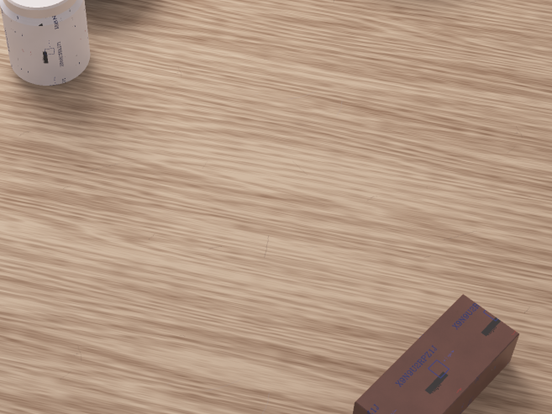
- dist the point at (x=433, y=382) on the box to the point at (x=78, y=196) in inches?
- 15.9 inches
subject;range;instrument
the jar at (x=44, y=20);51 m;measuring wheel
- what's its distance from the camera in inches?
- 51 m can't be right. It looks like about 51.3 inches.
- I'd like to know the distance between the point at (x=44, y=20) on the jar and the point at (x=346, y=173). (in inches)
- 13.3 inches
